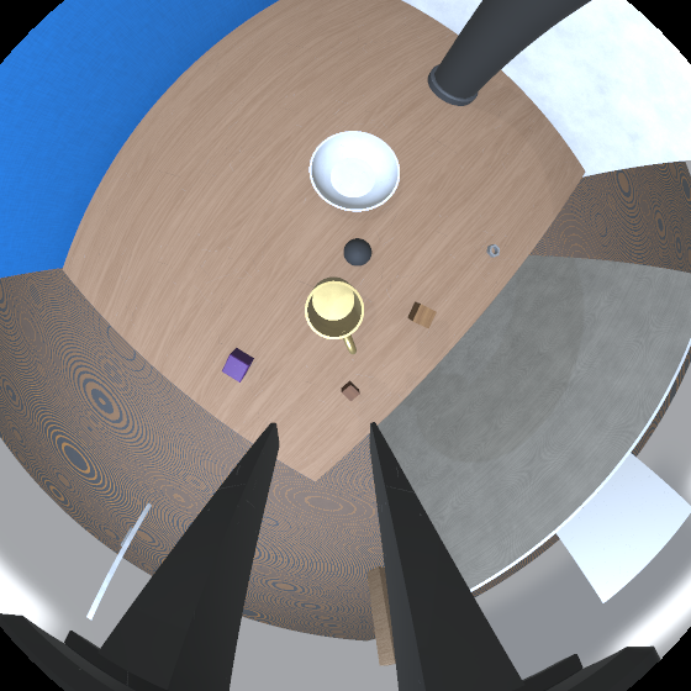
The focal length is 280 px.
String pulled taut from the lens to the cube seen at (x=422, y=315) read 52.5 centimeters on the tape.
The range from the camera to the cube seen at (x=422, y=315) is 52.5 centimeters.
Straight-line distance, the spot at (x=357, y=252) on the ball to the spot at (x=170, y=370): 50 centimeters.
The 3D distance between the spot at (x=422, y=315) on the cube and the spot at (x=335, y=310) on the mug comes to 17.3 centimeters.
